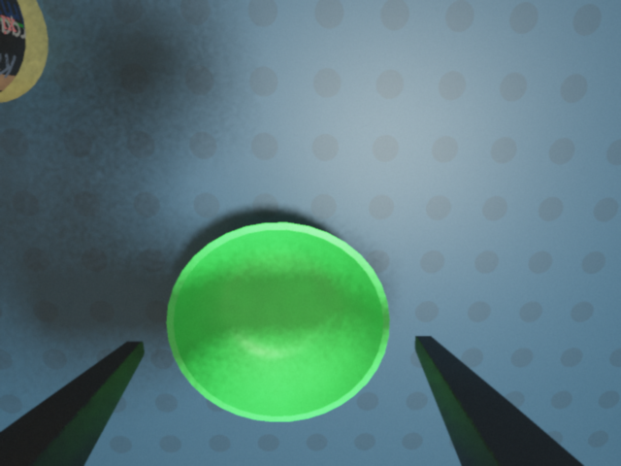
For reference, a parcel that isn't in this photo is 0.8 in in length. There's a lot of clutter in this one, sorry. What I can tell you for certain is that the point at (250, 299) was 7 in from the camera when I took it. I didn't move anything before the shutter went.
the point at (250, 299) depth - 7 in
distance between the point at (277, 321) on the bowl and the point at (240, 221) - 1.9 in
